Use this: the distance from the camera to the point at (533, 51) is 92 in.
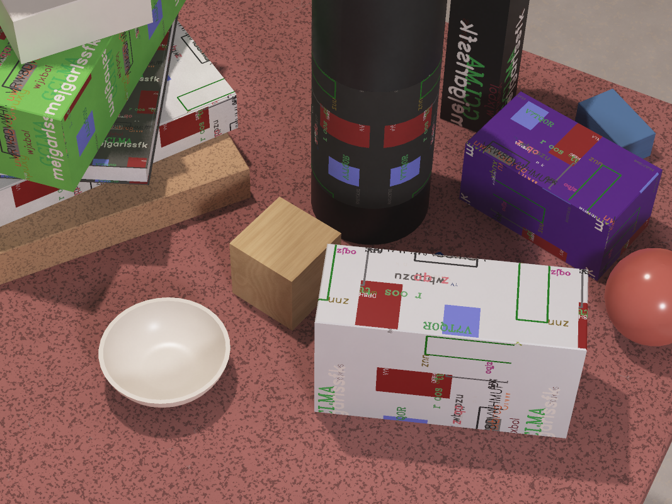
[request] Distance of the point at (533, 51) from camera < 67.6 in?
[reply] No
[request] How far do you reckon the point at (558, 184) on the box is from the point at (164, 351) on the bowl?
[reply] 11.7 in
